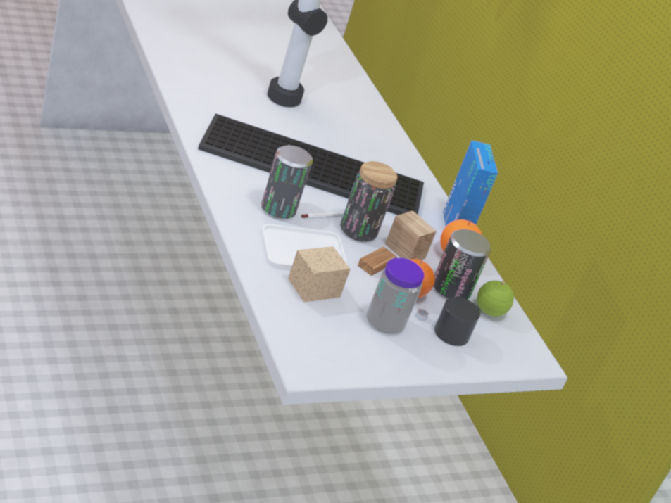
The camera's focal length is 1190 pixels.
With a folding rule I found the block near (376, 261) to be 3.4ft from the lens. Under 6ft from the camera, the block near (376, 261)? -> Yes.
